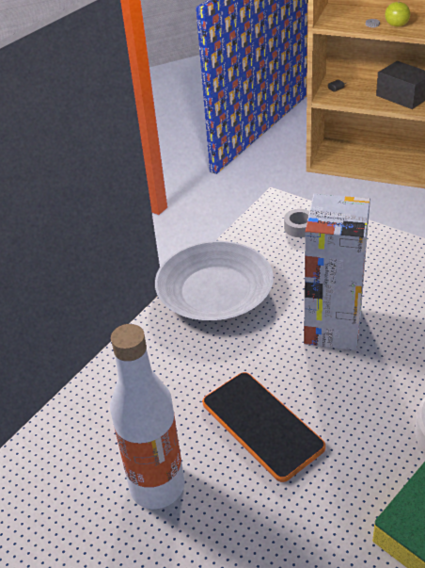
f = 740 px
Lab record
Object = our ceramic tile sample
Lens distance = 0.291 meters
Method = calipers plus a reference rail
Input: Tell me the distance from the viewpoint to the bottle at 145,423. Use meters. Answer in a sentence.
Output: The distance from the camera to the bottle at 145,423 is 0.712 meters.
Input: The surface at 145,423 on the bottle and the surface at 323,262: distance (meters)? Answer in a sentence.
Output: The straight-line distance between the surface at 145,423 on the bottle and the surface at 323,262 is 0.289 meters.
